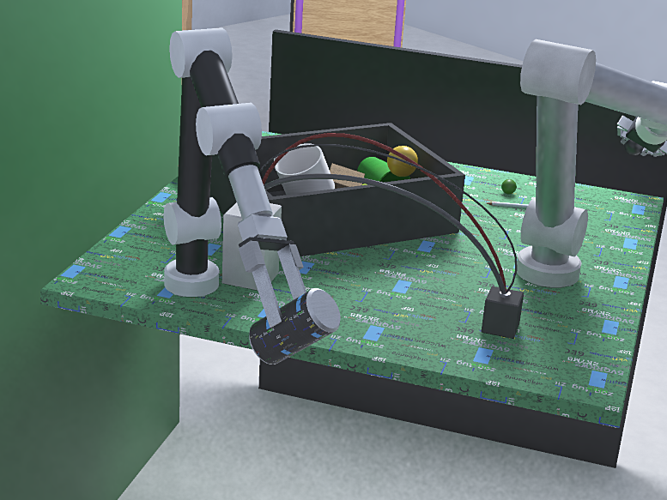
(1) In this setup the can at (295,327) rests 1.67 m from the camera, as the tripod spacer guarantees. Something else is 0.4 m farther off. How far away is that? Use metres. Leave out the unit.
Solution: 2.07
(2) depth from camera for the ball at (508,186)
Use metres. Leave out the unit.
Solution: 2.54
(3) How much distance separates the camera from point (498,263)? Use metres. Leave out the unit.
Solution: 1.98
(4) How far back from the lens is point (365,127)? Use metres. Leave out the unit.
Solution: 2.52
